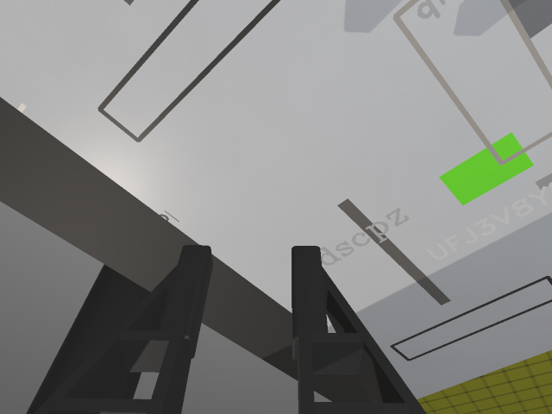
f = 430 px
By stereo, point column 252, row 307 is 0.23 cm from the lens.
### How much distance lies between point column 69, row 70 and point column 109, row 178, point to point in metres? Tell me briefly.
0.046 m or so.

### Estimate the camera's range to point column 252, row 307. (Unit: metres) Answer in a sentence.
0.23 cm can't be right. It looks like about 0.225 m.

